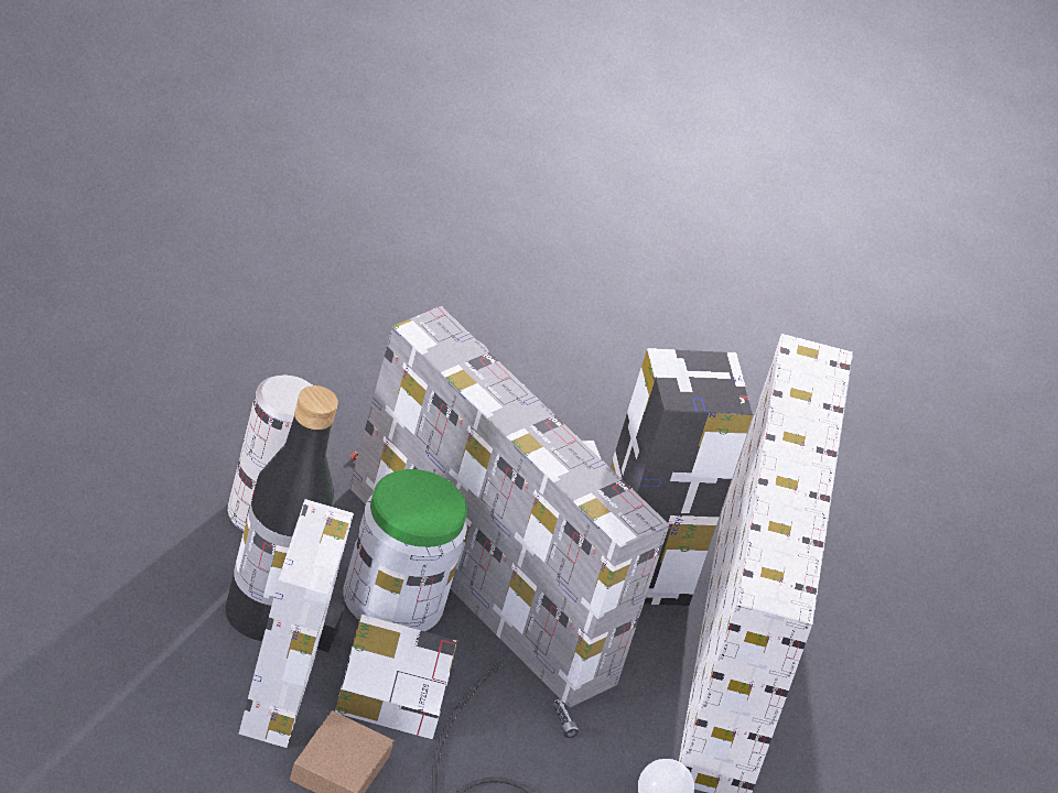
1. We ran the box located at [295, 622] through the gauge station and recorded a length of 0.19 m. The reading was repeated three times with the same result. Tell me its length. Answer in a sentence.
The true length of the box located at [295, 622], not its pixel size, is 0.19 m.
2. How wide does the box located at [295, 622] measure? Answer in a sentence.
Measured across, the box located at [295, 622] comes to 0.04 m.
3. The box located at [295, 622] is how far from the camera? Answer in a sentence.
The z-distance from the camera to the box located at [295, 622] is 3.88 m.
